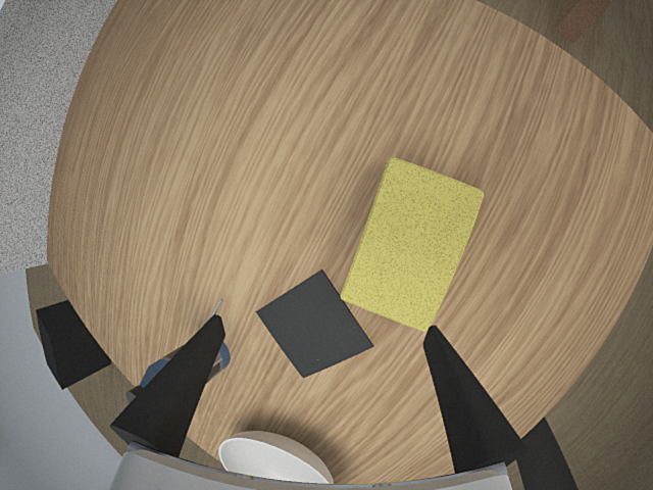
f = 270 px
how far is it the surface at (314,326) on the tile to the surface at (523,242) ~7.9 inches
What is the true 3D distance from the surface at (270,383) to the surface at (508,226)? ~11.2 inches
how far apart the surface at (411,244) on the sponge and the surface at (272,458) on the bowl ~13.5 inches
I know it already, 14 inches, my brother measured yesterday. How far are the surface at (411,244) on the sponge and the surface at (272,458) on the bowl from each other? 14 inches
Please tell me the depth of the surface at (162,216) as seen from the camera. ~11.8 inches
